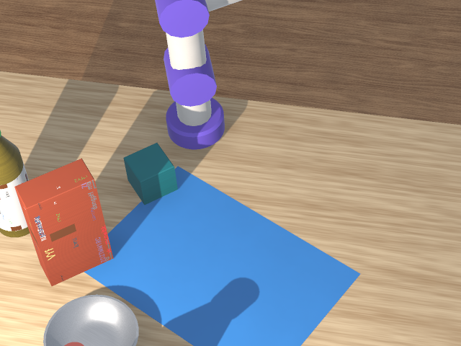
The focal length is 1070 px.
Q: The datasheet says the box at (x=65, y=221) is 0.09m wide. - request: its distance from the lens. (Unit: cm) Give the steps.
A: Actual size ~ 9.0 cm (your figure)
Edges: (30, 234), (101, 210)
Size in the image = sqrt((101 - 30)**2 + (234 - 210)**2) = 75 px
Distance from the camera = focal length * actual size / size in the image = 1070 * 9.0 / 75 = 128.4 cm
